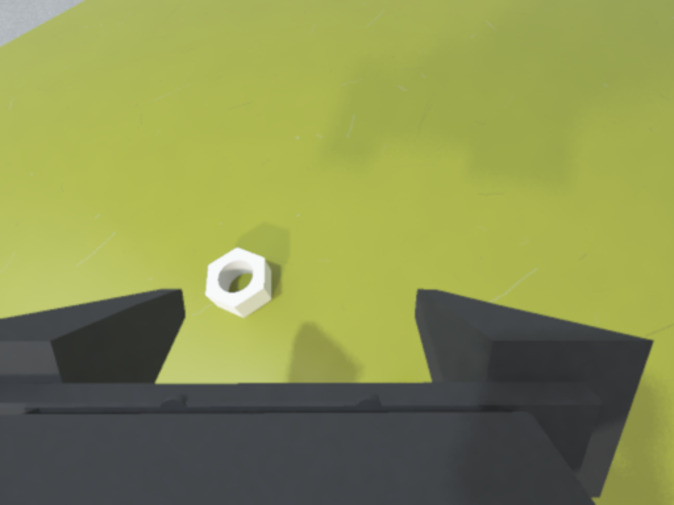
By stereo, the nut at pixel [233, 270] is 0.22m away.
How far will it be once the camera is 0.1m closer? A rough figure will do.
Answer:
0.12m
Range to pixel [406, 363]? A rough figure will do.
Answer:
Approximately 0.19m
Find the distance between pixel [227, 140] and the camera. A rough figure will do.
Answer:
Approximately 0.29m
